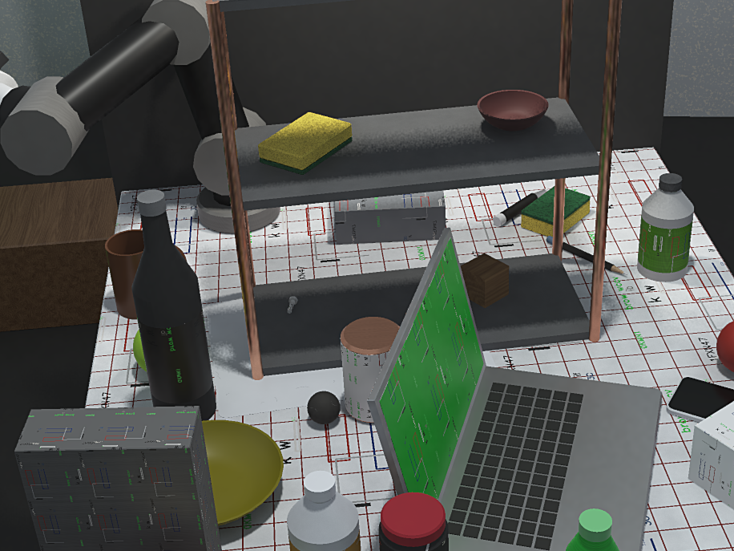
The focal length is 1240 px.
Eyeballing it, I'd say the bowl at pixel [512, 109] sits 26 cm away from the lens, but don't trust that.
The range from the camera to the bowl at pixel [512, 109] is 159.1 cm.
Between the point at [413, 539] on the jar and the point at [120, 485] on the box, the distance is 28.5 cm.
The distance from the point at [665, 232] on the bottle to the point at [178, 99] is 77.4 cm.
